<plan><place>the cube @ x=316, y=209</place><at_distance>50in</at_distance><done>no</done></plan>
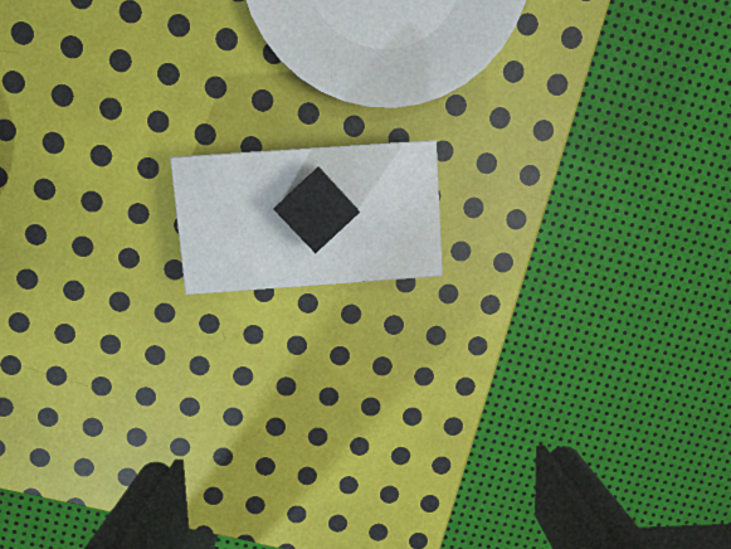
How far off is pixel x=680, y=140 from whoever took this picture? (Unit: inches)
Close to 44in.
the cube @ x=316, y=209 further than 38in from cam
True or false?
false
